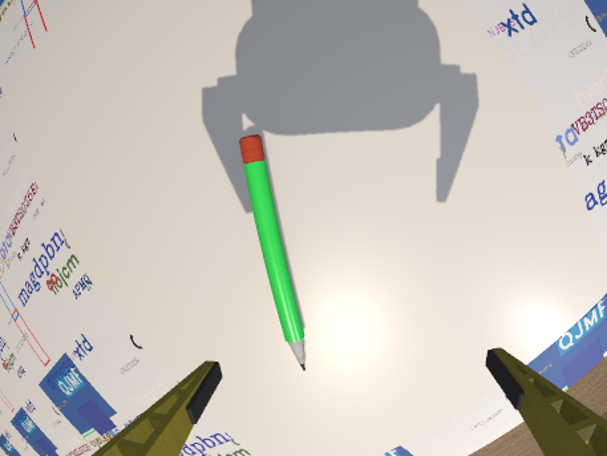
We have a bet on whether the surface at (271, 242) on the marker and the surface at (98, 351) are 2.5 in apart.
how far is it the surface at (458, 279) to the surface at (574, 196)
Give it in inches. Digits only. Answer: 3.6
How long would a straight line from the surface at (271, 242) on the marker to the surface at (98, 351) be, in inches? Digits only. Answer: 6.7
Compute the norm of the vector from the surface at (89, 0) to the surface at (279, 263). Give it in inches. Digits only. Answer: 8.8
